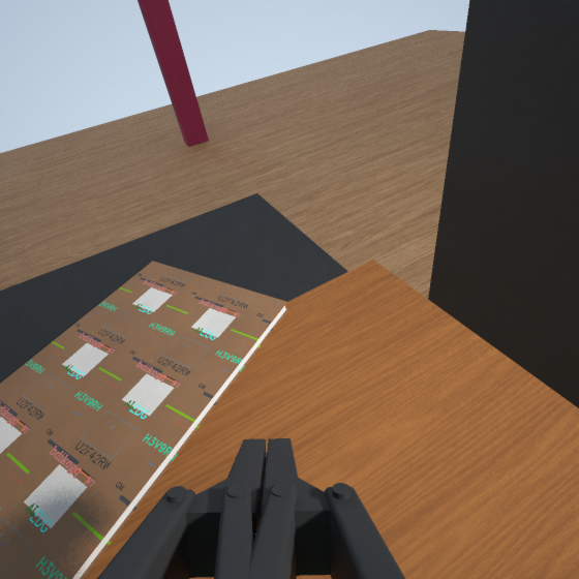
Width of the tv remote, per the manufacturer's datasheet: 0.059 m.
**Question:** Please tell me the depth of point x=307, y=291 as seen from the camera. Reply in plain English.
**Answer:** Seen from the camera, point x=307, y=291 lies at a depth of 0.331 m.

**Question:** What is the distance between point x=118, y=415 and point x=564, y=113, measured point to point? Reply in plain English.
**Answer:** Point x=118, y=415 and point x=564, y=113 are 0.584 m apart.

